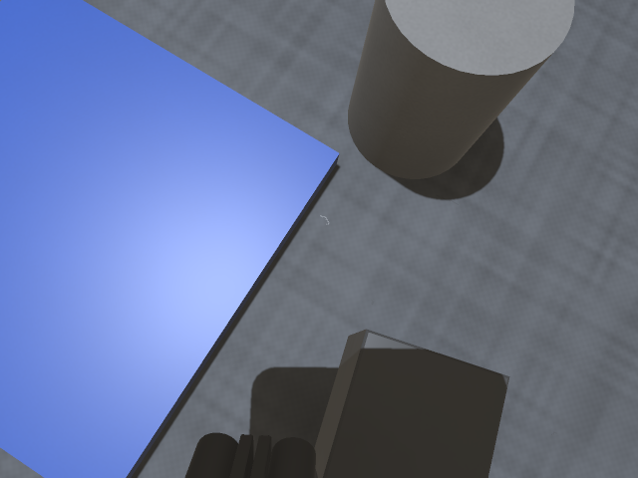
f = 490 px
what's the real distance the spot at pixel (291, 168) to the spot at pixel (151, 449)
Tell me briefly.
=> My estimate is 8.1cm.
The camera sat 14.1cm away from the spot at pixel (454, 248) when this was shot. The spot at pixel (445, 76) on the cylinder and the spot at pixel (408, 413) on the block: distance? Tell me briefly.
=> I get 6.7cm.
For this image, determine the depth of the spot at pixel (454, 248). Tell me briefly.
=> The camera is 14.1cm from the spot at pixel (454, 248).
